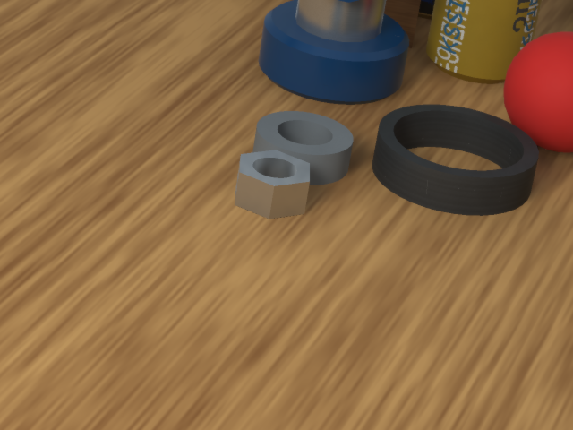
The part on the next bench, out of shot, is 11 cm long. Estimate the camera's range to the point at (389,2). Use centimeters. 130.5 cm
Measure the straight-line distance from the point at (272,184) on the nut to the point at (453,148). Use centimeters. 16.2 cm
